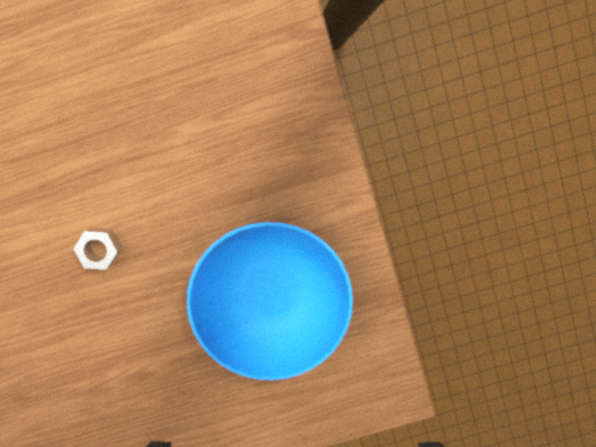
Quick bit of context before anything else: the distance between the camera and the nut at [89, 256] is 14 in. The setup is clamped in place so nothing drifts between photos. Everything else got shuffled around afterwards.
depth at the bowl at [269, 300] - 14.9 in
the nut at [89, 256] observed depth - 14 in
